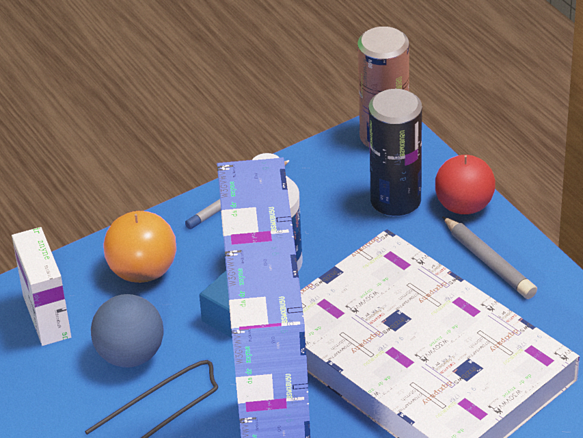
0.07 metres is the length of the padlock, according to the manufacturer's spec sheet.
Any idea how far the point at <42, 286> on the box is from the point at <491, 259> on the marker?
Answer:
Approx. 0.45 metres
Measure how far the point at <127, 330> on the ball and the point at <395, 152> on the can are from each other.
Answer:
Approx. 0.33 metres
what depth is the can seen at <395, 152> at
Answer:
Approx. 1.96 metres
